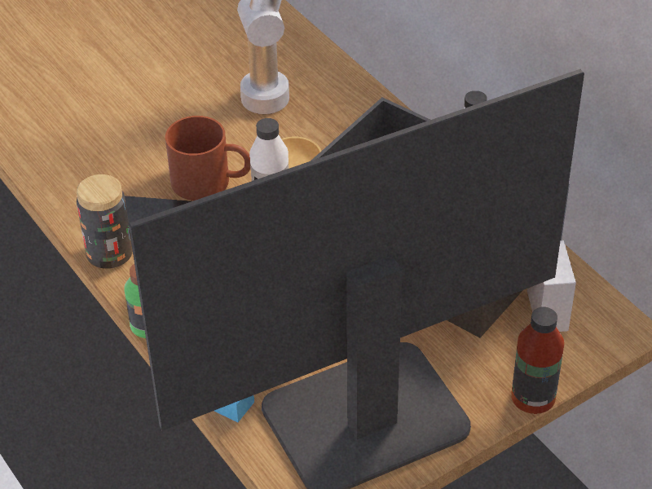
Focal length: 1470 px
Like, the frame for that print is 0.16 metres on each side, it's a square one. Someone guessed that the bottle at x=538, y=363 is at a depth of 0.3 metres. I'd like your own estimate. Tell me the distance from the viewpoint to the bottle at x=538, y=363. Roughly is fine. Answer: approximately 1.7 metres
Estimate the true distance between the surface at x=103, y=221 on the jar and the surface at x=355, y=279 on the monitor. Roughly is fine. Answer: approximately 0.5 metres
